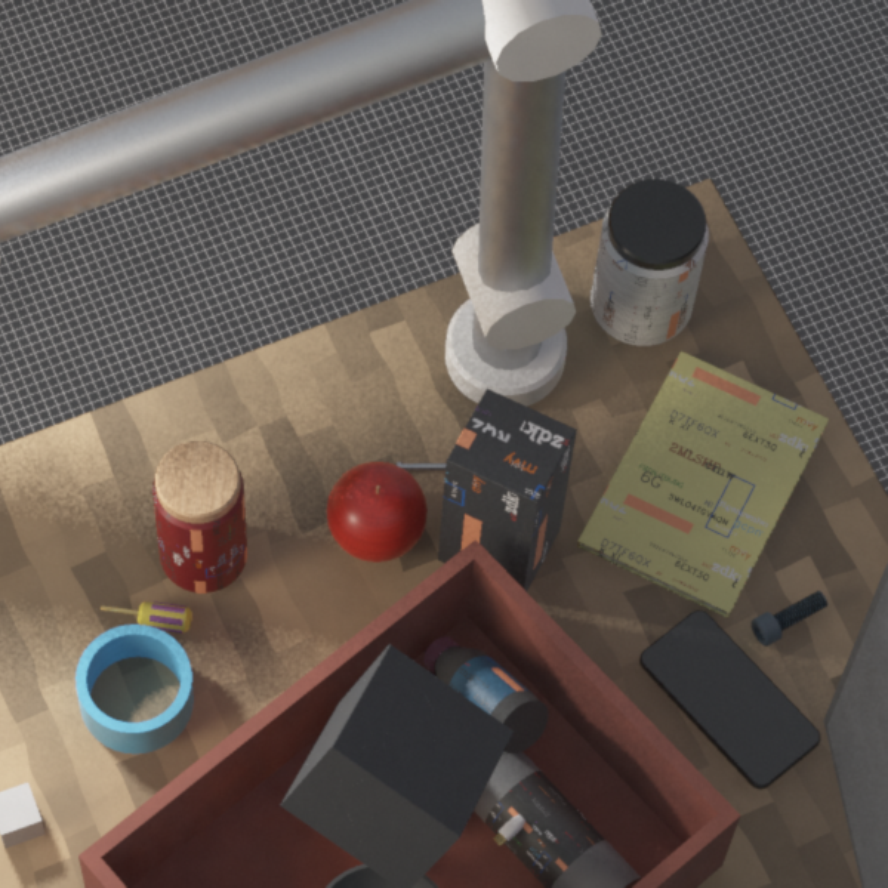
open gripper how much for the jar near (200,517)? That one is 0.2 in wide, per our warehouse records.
About 0.2 feet, going by the photo. Is 0.2 in a typo?
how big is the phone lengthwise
0.5 feet.
